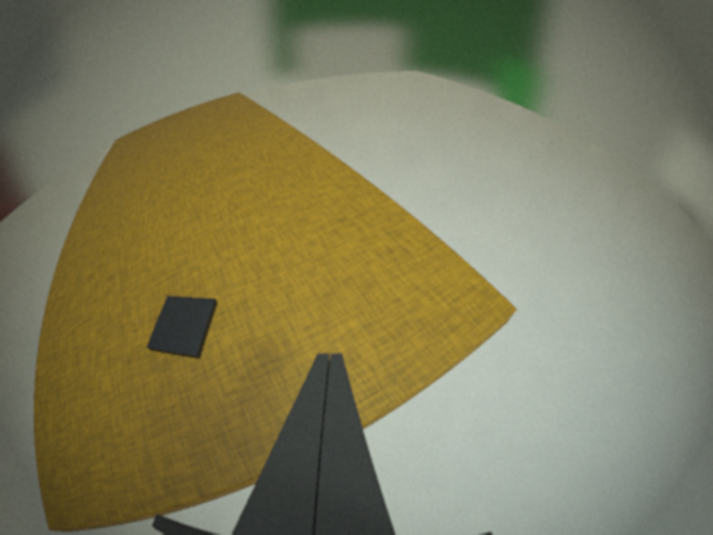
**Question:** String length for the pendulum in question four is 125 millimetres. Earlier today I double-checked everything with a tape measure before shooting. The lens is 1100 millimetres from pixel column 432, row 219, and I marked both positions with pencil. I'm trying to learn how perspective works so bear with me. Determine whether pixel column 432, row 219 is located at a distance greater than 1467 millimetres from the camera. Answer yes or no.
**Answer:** no

